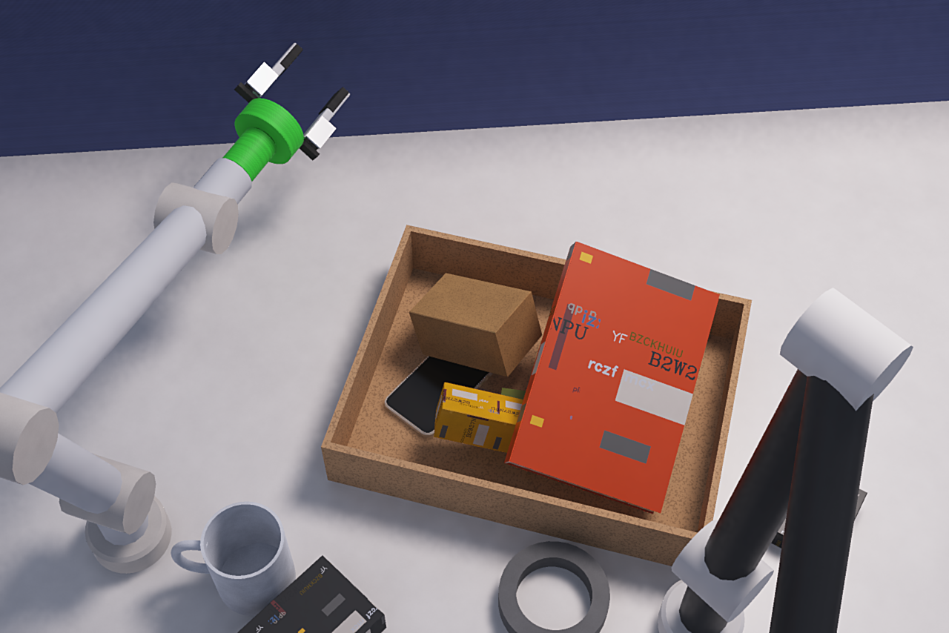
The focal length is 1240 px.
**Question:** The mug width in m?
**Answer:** 0.1m

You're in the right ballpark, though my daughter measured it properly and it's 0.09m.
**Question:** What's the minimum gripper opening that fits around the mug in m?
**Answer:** 0.09m

